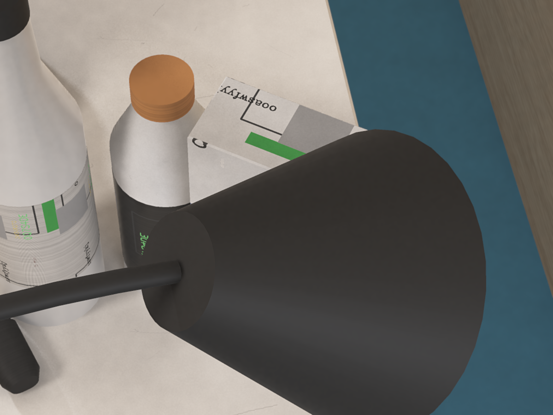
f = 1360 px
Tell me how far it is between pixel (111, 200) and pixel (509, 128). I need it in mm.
about 952 mm
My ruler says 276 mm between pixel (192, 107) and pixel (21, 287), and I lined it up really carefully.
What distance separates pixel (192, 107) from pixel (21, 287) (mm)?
276 mm
